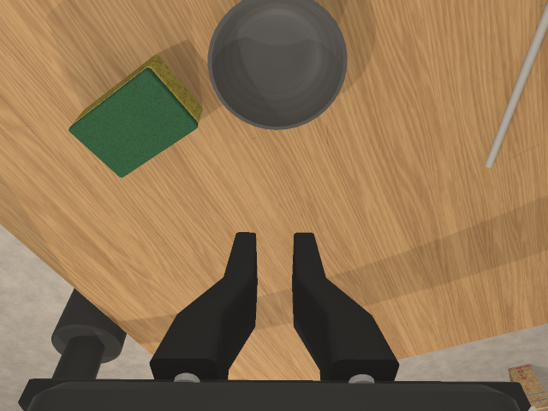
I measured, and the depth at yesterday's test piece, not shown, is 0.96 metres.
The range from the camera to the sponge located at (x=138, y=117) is 0.328 metres.
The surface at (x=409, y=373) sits 2.183 metres from the camera.
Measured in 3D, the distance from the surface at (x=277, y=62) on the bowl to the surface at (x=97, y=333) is 0.412 metres.
